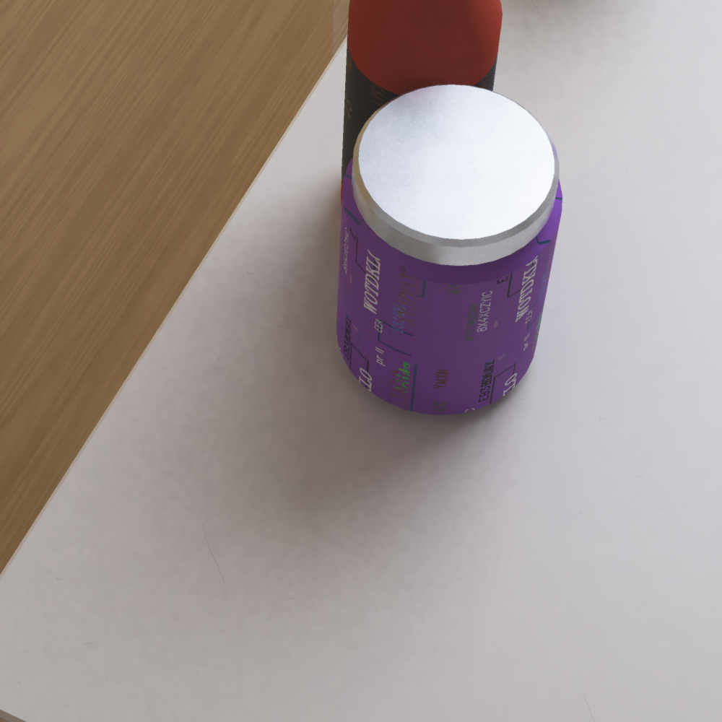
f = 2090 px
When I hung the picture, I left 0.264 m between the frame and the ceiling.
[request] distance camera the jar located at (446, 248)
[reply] ~0.728 m
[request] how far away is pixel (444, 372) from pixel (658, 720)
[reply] ~0.151 m
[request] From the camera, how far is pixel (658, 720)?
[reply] ~0.754 m
